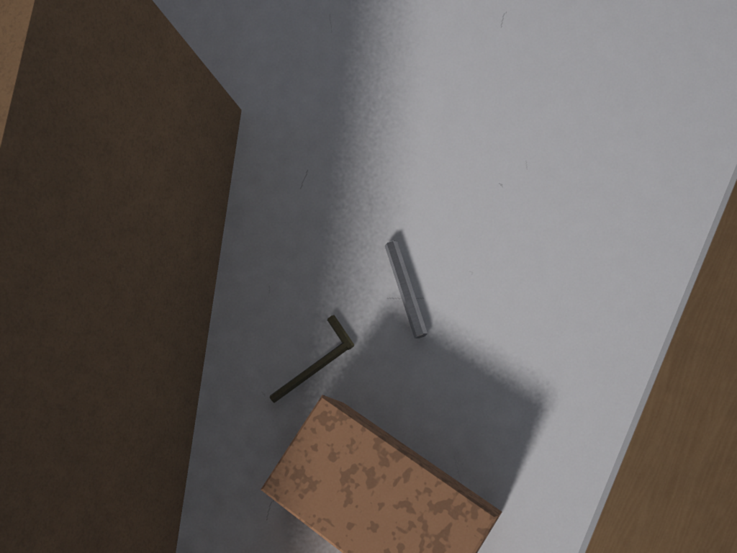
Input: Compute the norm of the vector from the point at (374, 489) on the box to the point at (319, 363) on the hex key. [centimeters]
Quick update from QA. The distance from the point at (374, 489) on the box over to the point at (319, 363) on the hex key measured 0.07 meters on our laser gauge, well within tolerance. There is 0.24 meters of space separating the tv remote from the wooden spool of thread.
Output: 7 cm.
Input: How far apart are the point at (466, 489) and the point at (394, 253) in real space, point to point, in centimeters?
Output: 10.7 cm.
